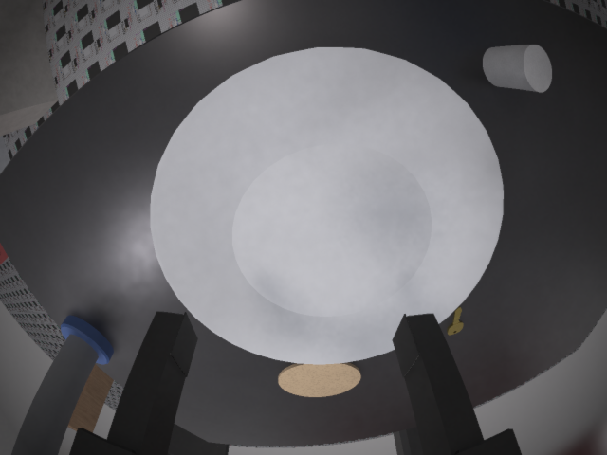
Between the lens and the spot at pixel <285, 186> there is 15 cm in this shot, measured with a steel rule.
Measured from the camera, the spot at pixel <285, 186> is 15 cm away.
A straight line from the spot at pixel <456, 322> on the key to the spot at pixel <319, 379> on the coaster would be 16.7 cm long.
